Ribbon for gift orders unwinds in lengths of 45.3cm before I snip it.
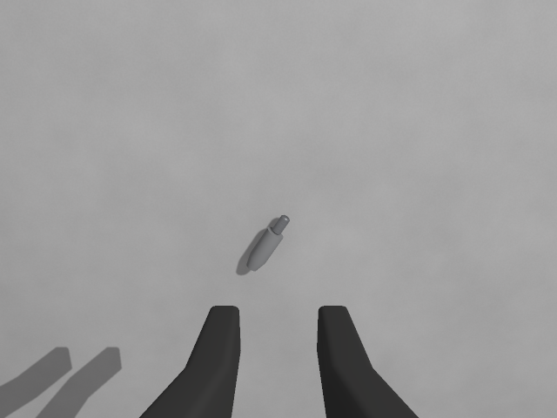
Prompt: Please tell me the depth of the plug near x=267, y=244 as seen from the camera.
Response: 21.4cm

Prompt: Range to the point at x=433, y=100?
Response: 19.9cm

